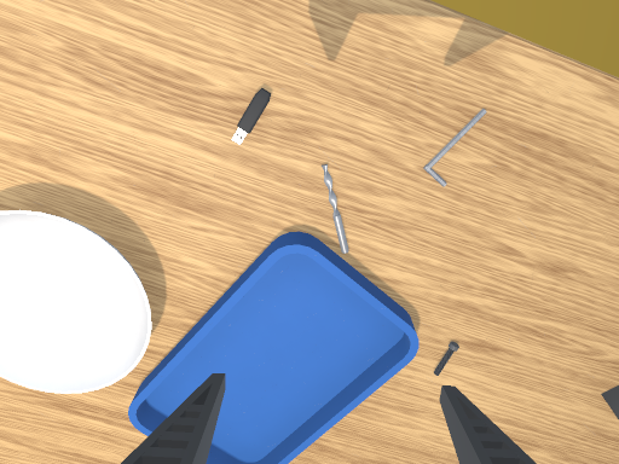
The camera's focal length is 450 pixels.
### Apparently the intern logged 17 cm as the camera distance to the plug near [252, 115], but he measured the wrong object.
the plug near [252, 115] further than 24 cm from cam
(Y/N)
Y

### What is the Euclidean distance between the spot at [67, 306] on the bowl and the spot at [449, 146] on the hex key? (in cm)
37.2 cm

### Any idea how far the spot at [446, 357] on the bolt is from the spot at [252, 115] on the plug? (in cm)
29.2 cm

